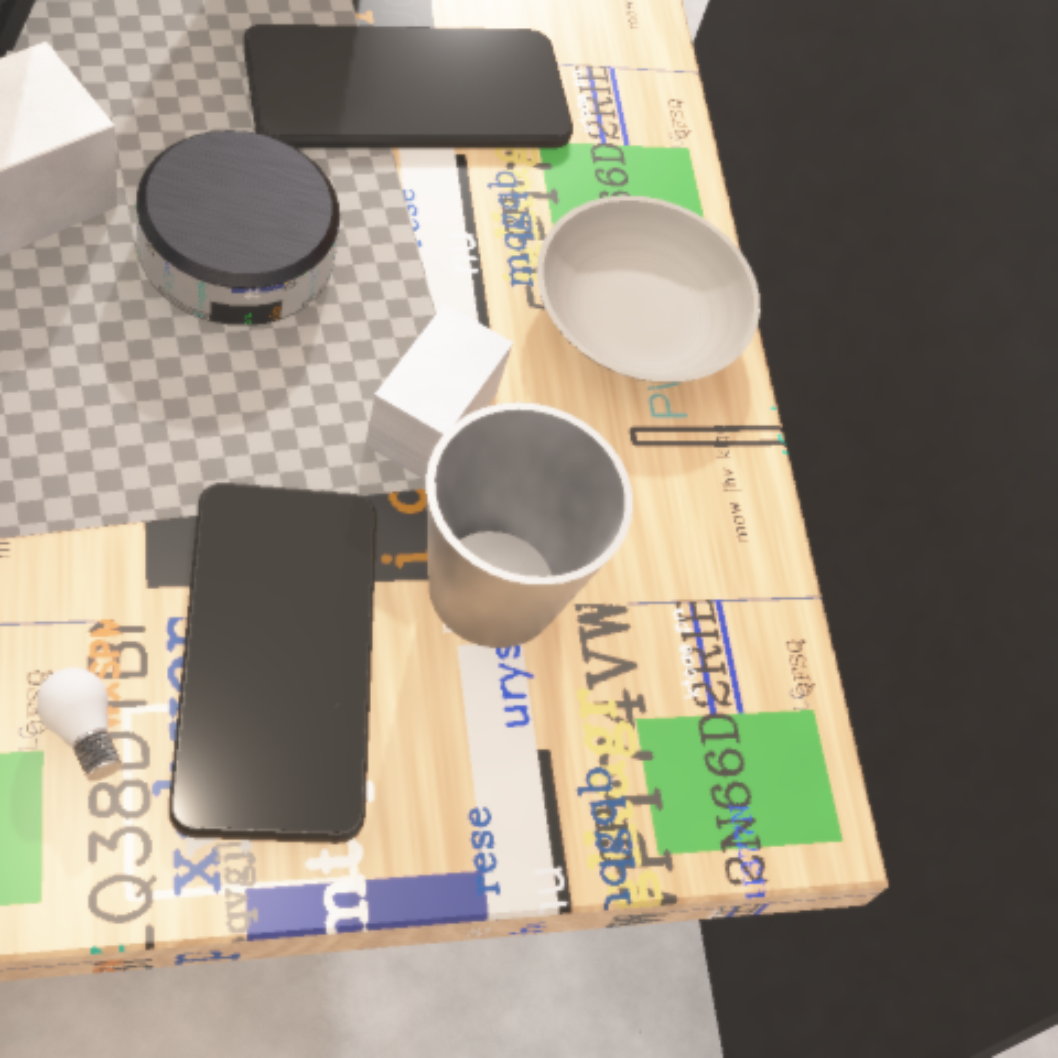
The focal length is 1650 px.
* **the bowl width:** 103 millimeters.
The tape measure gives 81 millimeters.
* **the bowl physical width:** 81 millimeters.
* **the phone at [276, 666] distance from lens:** 495 millimeters.
